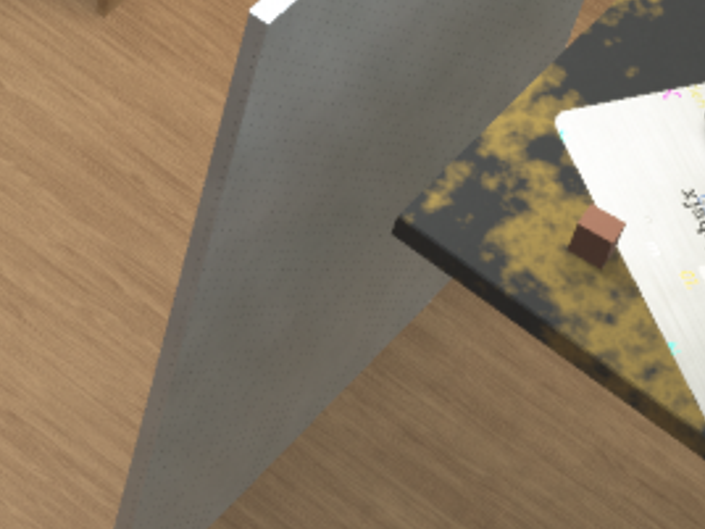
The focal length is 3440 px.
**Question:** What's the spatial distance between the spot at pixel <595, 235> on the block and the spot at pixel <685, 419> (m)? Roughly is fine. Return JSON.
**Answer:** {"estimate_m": 0.2}

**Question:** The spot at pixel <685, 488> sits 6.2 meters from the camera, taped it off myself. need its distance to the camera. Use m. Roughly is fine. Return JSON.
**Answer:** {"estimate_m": 6.2}

